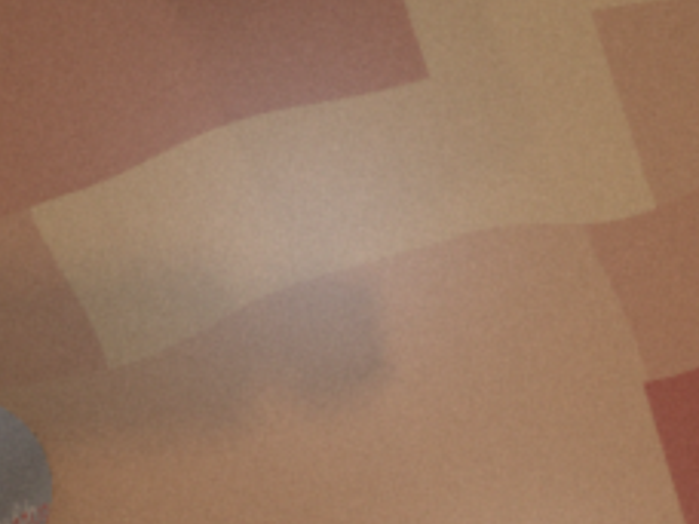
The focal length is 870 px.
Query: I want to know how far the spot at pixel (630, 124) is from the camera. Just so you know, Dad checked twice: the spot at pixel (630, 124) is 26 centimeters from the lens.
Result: 26 centimeters
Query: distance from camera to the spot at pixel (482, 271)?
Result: ~25.5 centimeters
